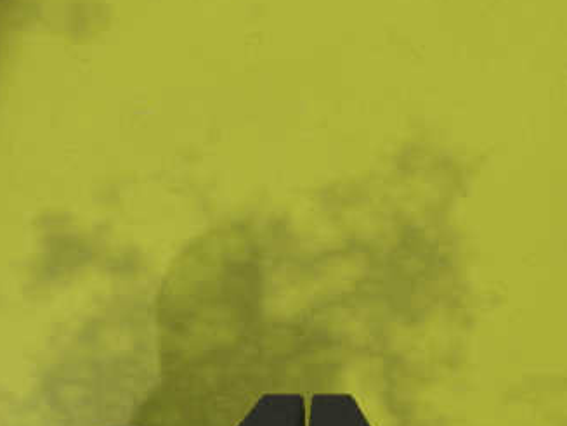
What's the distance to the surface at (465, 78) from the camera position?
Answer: I'd say 23.3cm.
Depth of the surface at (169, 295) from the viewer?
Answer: Around 26.9cm.
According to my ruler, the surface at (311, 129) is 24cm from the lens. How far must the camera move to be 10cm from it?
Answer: That comes to 14cm.
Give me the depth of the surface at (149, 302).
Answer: It's 26.7cm away.
